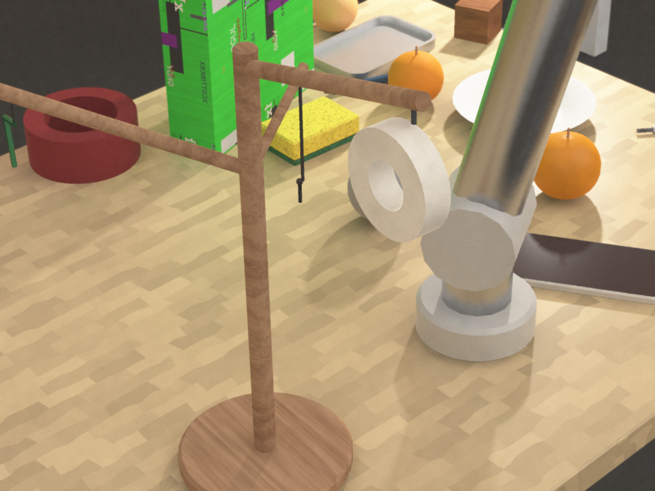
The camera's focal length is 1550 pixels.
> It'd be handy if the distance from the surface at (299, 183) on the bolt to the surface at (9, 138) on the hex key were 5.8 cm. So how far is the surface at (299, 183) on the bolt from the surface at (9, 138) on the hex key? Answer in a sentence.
I get 22.7 cm.
